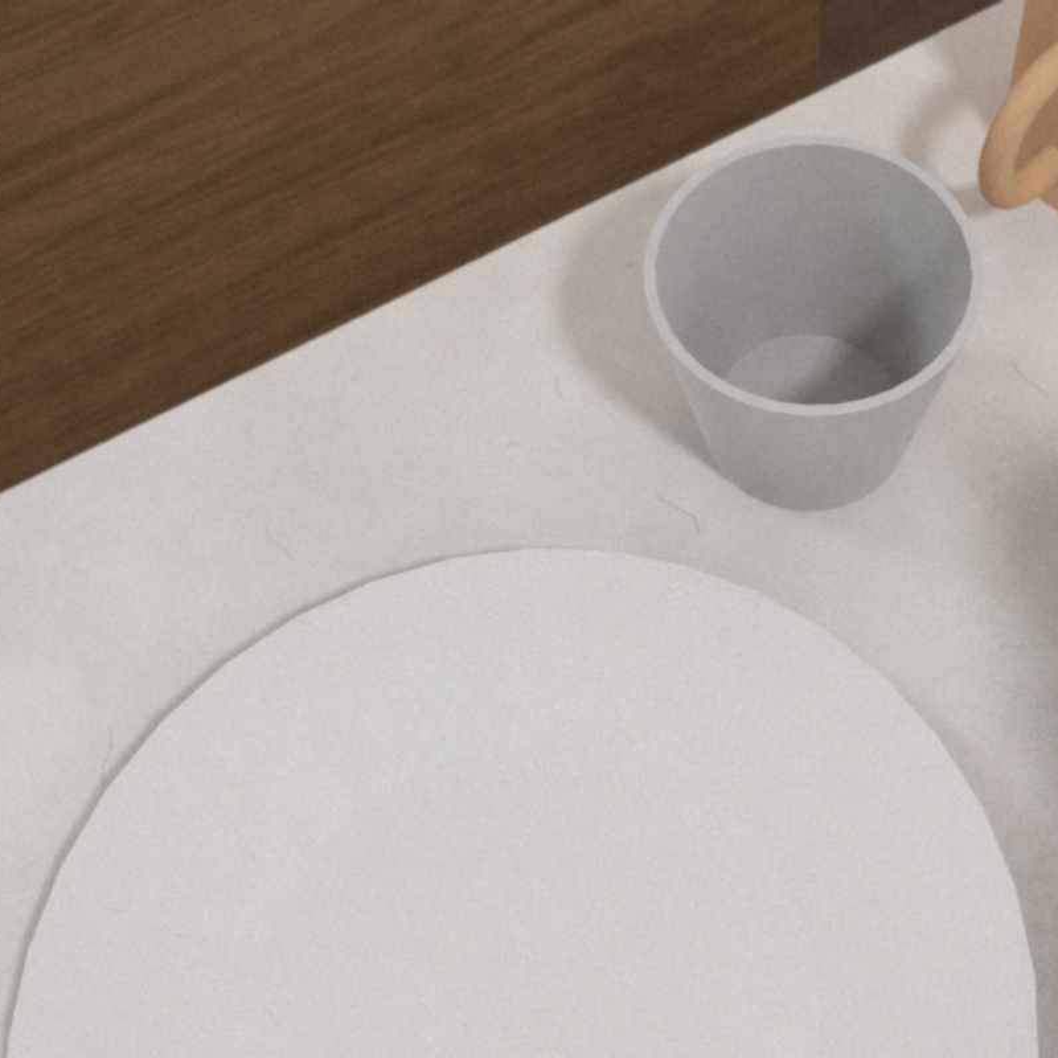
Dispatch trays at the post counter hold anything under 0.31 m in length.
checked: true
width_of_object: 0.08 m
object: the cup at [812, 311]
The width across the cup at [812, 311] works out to 0.08 m.
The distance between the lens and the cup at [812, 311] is 0.47 m.
